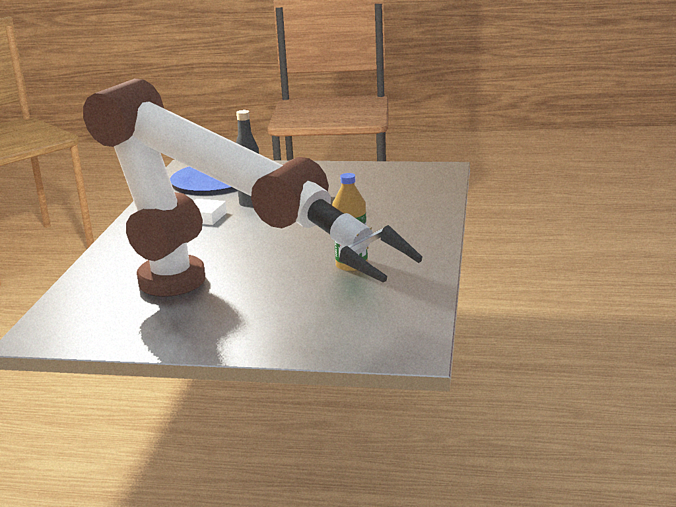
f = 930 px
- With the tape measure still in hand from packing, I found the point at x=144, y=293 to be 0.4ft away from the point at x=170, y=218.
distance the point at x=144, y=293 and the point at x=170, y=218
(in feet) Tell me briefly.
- 0.4ft
